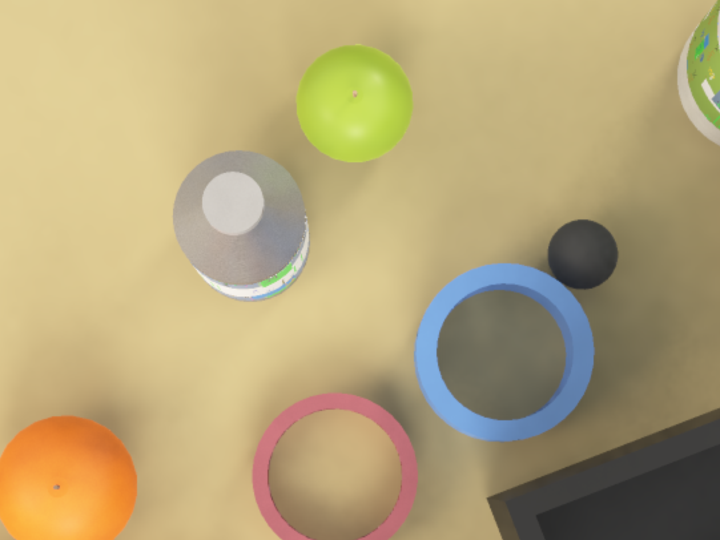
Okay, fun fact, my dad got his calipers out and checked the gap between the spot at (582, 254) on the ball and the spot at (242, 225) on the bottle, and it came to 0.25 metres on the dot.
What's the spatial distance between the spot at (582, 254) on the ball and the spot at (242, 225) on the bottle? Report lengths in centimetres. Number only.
25

